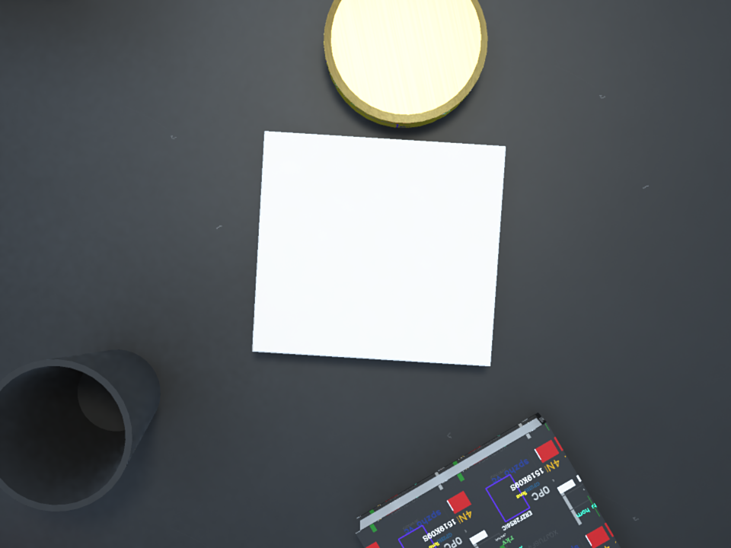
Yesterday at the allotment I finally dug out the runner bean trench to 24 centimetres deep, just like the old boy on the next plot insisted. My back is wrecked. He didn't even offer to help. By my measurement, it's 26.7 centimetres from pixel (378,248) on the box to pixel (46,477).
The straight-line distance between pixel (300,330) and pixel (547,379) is 19.2 centimetres.
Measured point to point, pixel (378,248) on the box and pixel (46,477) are 26.7 centimetres apart.
